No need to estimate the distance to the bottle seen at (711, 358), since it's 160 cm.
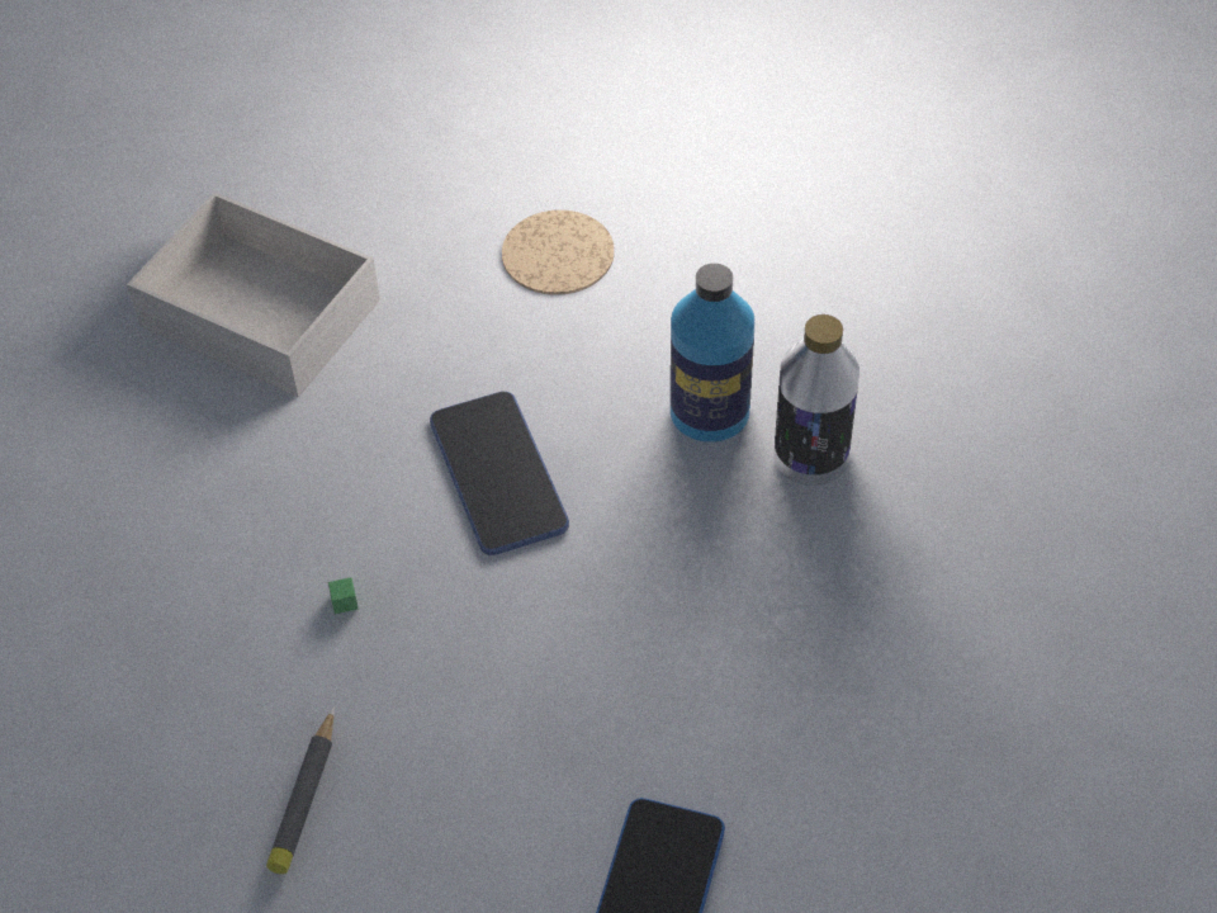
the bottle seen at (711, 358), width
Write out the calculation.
Distance from the camera ≈ 160.0 cm, as given
Opposite edges: (671, 352), (752, 352)
Span in the image = 752 - 671 = 81 px
Focal length ≈ 1980 px
Physical span = distance from the camera * span in the image / focal length = 160.0 * 81 / 1980 = 6.5 cm
